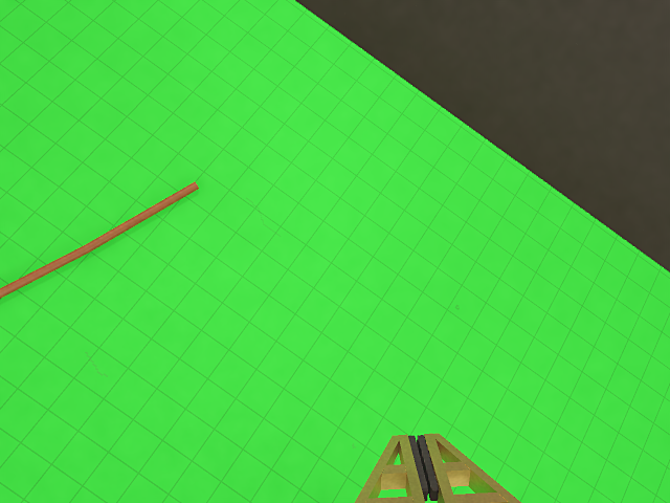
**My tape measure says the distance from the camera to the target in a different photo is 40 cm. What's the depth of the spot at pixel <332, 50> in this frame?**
21.1 cm

